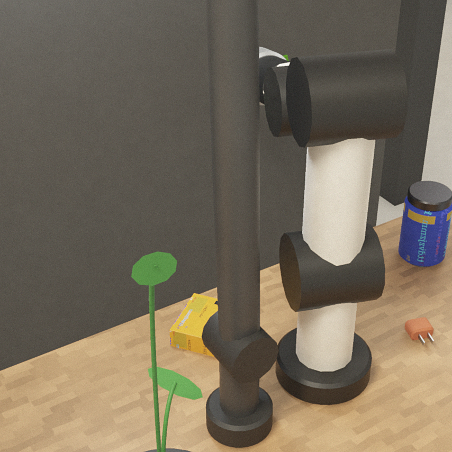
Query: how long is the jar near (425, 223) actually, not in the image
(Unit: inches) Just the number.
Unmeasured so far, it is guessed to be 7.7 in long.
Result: 4.9
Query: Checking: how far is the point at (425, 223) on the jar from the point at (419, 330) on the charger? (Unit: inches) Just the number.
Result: 6.7
